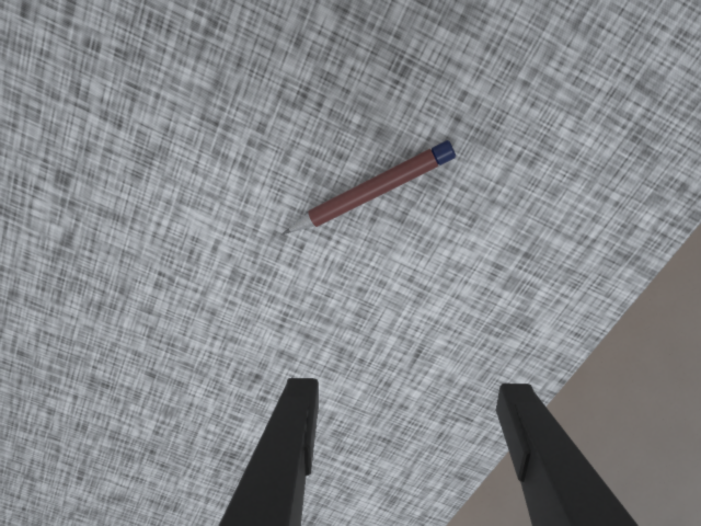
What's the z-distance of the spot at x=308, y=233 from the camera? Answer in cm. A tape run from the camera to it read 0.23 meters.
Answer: It's 23 centimetres away.
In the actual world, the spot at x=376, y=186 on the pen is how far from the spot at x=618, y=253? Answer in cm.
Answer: I get 11.3 centimetres.
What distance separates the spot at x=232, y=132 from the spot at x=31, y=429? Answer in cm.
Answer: 21.5 centimetres
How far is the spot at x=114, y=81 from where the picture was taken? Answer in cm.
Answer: Depth: 20.5 centimetres.
